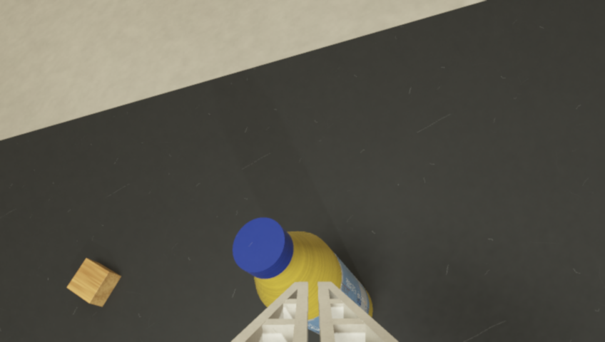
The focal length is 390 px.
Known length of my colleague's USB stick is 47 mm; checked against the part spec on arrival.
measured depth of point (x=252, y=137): 482 mm.
